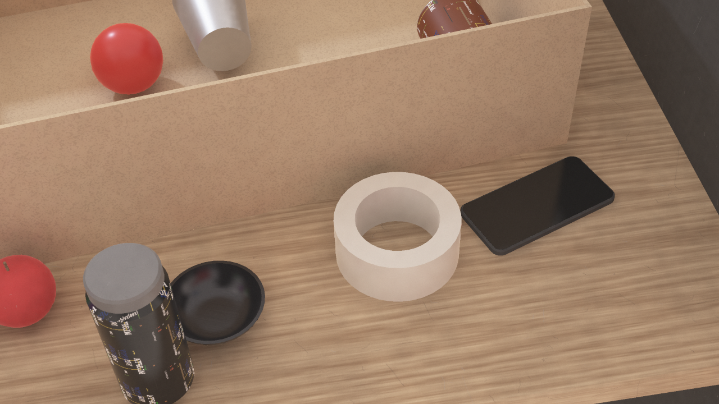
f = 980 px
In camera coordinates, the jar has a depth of 0.71 metres.
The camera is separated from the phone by 0.93 metres.
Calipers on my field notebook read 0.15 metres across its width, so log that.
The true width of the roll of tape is 0.11 metres.
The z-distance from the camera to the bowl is 0.87 metres.
